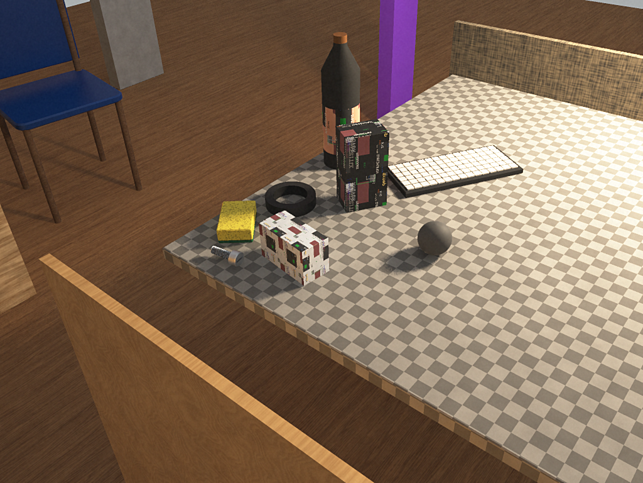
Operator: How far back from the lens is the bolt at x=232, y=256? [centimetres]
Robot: 116.2 cm
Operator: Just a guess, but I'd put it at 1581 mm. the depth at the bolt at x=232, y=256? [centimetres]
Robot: 116.2 cm
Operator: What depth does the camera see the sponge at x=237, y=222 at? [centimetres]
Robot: 124.2 cm
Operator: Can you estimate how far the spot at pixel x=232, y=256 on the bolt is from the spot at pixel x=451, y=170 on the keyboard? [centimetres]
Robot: 57.1 cm
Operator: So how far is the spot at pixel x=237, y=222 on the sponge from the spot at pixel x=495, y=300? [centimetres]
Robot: 52.8 cm
